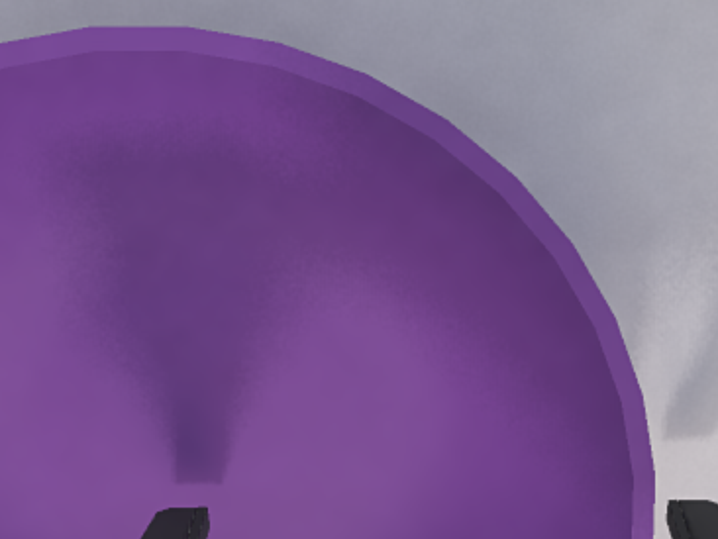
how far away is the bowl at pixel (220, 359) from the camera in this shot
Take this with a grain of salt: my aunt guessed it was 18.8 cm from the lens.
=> Around 16.3 cm.
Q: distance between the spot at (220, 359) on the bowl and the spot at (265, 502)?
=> I'd say 2.5 cm.
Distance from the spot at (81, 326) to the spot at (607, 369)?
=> About 8.3 cm, straight-line.
